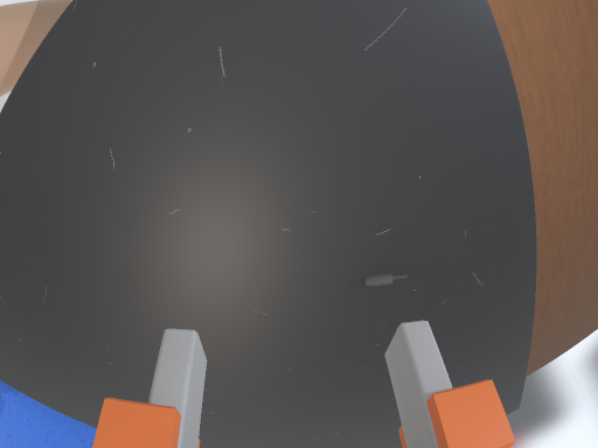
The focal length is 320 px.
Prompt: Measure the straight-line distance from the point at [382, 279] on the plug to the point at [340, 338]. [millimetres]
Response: 102 mm.

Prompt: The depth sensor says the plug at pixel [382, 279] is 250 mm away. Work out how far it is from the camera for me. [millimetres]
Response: 250 mm.

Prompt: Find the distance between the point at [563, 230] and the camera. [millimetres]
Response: 1400 mm.

